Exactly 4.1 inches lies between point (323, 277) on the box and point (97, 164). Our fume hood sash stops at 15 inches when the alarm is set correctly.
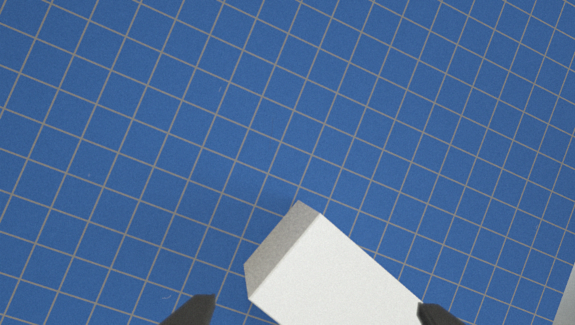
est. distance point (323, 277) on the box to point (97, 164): 4.1 inches.
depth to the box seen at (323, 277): 5 inches.
